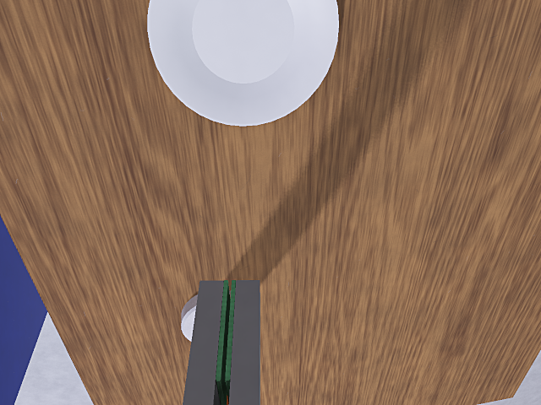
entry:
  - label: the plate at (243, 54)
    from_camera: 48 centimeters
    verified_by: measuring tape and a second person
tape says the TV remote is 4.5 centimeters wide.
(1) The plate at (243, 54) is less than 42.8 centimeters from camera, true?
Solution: no
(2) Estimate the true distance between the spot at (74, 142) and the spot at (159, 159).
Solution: 10.5 centimeters
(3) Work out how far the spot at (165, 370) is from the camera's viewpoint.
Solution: 79.5 centimeters
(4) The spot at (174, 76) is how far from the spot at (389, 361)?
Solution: 79 centimeters
